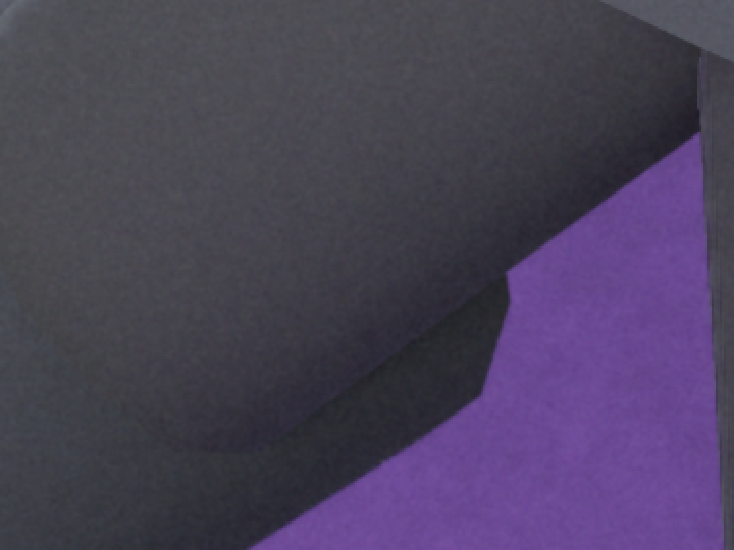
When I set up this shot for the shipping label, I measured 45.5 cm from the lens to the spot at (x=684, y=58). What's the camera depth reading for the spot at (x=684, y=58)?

45.5 cm.

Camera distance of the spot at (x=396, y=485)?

201.4 cm.

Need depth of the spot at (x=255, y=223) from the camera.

51.1 cm.

